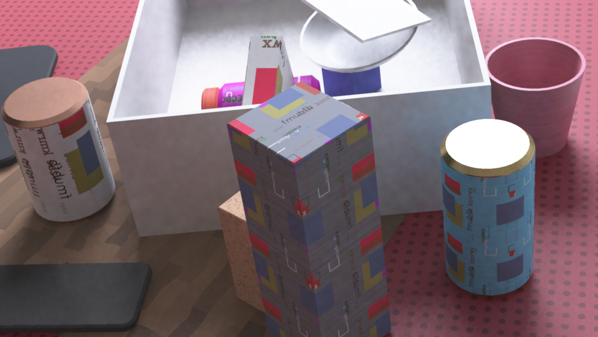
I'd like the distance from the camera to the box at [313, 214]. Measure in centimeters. 64.4
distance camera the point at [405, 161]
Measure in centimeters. 82.9
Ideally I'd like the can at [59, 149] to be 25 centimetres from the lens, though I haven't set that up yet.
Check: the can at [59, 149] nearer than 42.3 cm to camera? no
